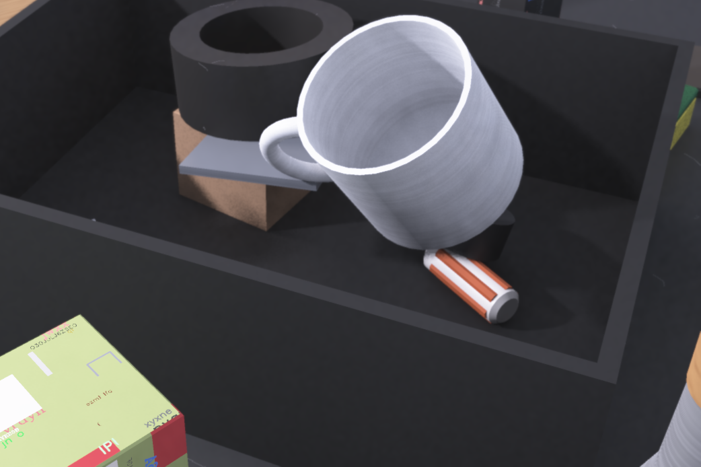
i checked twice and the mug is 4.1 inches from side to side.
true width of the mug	4.1 inches
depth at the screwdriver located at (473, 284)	20.7 inches
